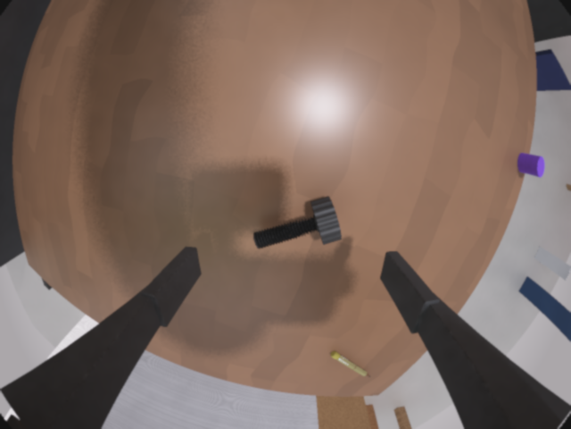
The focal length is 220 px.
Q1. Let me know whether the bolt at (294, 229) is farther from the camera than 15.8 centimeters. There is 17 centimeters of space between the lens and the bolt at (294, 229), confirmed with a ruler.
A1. yep

